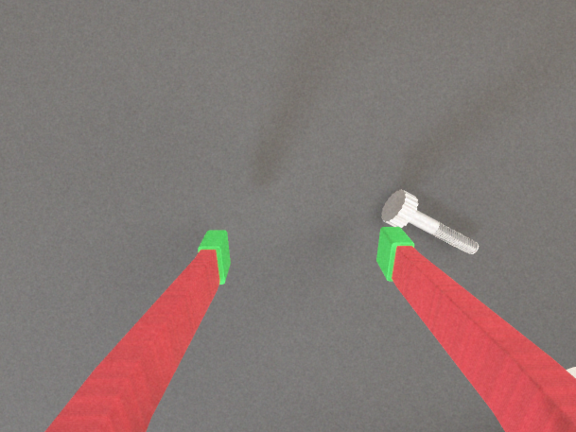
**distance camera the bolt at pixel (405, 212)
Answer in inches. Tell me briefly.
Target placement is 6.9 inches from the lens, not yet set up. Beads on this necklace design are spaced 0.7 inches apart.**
7.1 inches.

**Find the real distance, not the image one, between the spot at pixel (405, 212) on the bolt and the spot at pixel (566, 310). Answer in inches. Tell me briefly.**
Just about 7.2 inches.

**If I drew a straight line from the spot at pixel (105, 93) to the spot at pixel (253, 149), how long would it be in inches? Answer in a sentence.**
The distance is about 3.8 inches.

